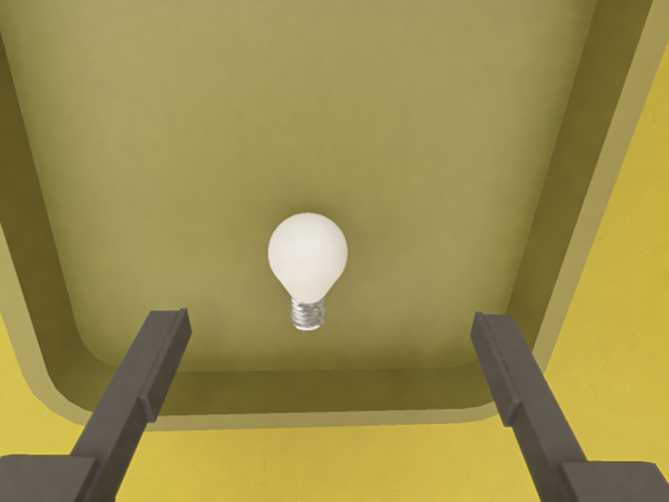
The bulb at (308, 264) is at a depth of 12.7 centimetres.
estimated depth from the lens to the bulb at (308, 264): 12.7 centimetres
